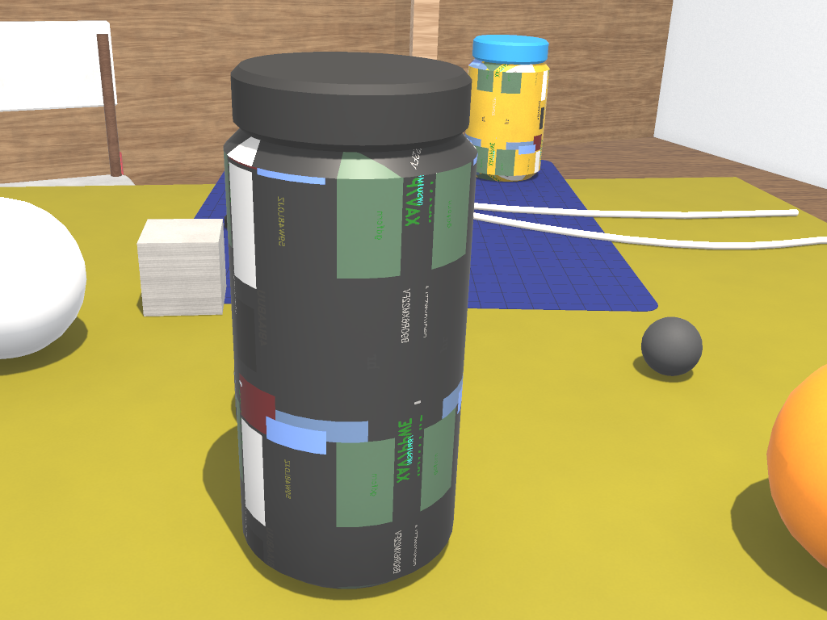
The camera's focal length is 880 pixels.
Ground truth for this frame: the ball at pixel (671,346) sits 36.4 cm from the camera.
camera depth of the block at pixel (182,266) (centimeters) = 40.8
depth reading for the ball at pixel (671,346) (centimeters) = 36.4
